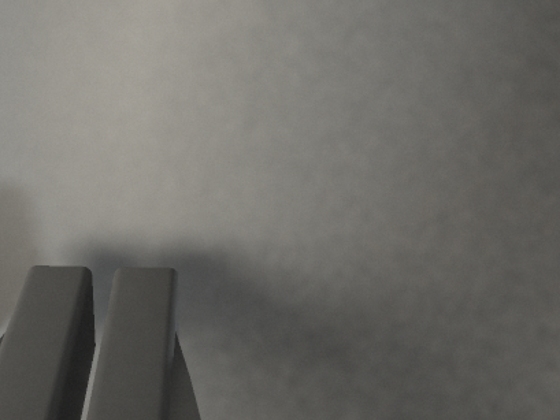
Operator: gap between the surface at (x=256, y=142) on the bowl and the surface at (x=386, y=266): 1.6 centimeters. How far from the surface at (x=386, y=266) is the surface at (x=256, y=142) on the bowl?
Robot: 1.6 centimeters.
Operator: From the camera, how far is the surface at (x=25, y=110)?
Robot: Roughly 6.3 centimeters.
